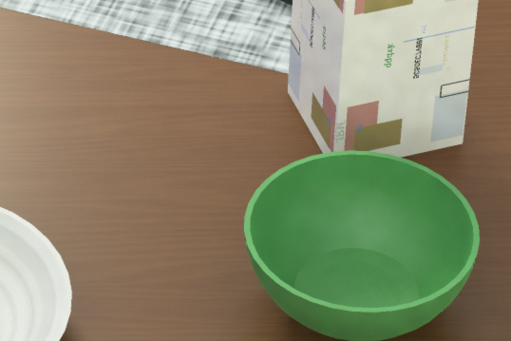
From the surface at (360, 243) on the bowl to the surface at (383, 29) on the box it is 0.4 feet.
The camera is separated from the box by 4.7 feet.
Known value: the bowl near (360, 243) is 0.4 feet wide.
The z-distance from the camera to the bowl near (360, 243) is 4.8 feet.
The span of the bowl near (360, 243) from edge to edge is 0.4 feet.
